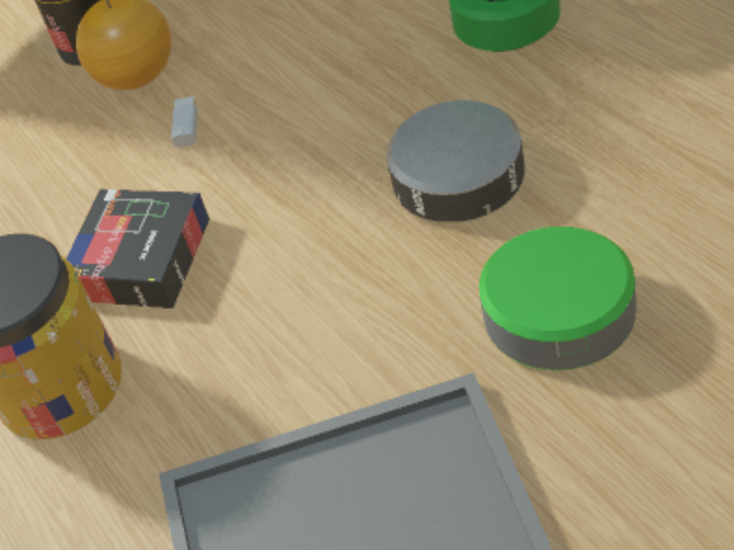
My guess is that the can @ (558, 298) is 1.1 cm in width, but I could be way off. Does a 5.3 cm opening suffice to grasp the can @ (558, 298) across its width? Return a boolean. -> False
